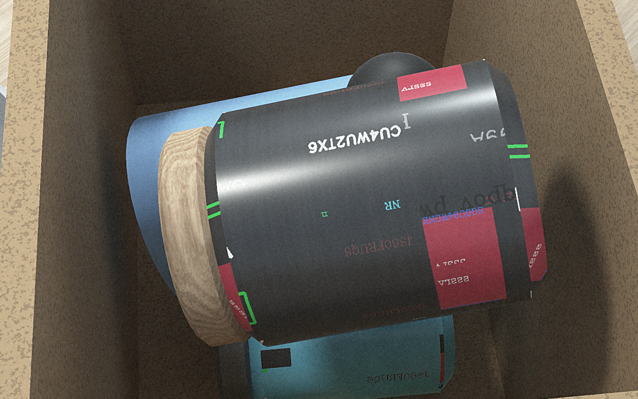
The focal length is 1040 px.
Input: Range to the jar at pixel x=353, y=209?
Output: approx. 30.4 cm
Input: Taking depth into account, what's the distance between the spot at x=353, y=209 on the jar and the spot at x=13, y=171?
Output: approx. 10.3 cm
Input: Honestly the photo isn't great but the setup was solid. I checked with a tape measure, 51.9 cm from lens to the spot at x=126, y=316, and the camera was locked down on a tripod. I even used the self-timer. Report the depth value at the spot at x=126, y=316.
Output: 51.9 cm
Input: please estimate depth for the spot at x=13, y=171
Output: approx. 33.7 cm
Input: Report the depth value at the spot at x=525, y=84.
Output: approx. 45.7 cm
